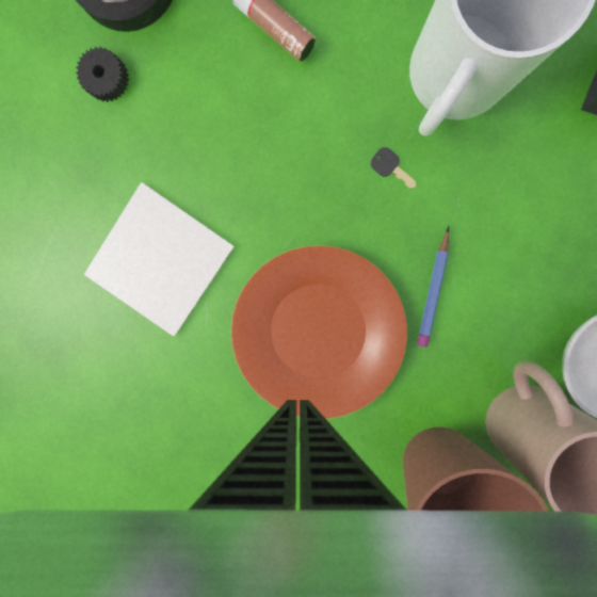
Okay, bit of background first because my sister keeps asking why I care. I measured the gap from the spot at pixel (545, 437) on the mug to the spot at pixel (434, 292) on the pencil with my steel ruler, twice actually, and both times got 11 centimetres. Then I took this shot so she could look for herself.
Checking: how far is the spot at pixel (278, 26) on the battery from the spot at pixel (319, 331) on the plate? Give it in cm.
20.7
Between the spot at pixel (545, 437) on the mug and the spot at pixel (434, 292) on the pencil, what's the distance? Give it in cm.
11
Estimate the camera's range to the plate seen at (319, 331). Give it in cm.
30.1
